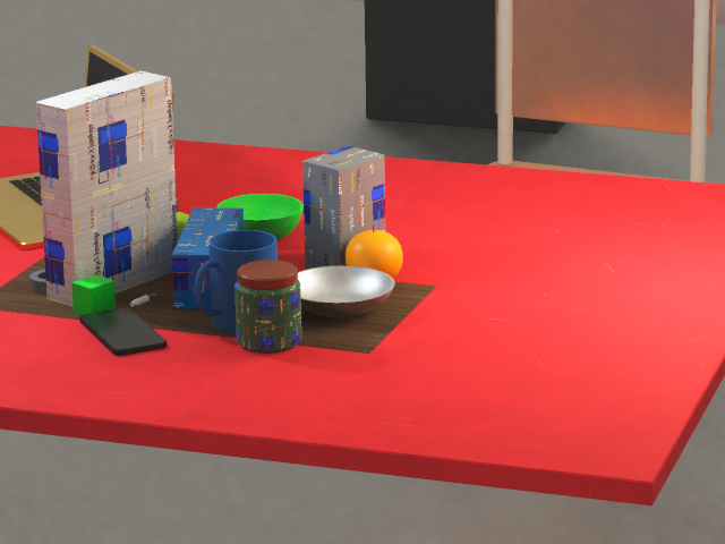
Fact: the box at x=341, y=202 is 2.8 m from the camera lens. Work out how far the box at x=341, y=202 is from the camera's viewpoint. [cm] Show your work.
Depth ~ 280.0 cm (given)
So the depth is 280.0 cm.
